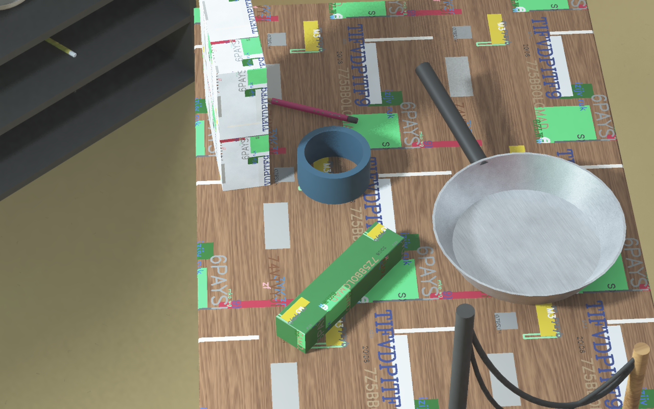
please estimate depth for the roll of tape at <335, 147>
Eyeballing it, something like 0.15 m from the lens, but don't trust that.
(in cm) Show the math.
Real size ≈ 9.2 cm
Endpoints: (297, 165), (370, 165)
Size in pixels = 370 − 297 = 73 px
Focal length ≈ 1920 px
Distance = focal length × real size / size in pixels = 1920 × 9.2 / 73 = 242.0 cm
